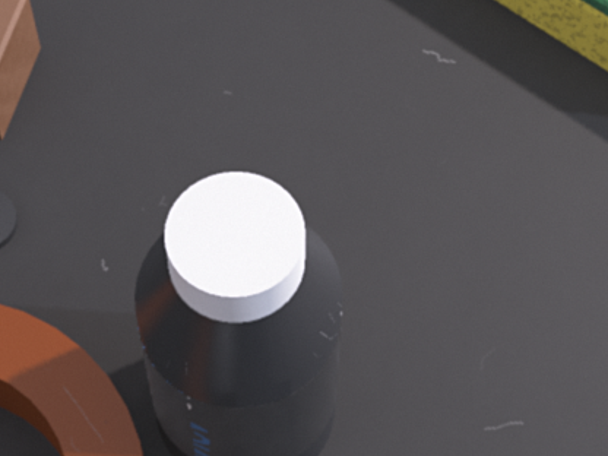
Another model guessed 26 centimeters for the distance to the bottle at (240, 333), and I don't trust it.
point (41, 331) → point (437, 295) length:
11 centimeters
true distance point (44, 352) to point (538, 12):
18.1 centimeters
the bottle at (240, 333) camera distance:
35.5 centimeters
